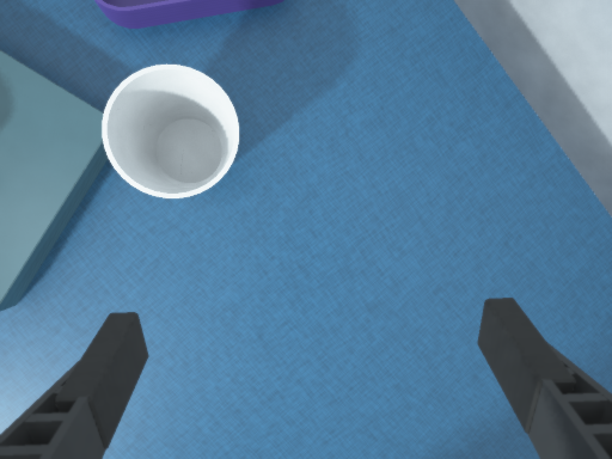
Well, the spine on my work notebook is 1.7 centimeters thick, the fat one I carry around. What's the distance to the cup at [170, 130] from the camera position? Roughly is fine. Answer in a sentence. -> It's roughly 35 centimeters from the lens.
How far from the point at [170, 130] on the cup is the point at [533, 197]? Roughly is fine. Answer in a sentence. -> I'd say 32 centimeters.
